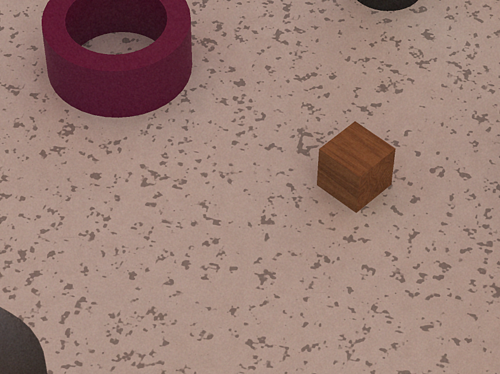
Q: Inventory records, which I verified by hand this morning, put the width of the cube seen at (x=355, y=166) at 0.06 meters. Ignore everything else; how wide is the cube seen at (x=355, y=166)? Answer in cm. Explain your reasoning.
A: True size = 6.0 cm (given)
No estimate is needed, so the answer is 6.0 cm.
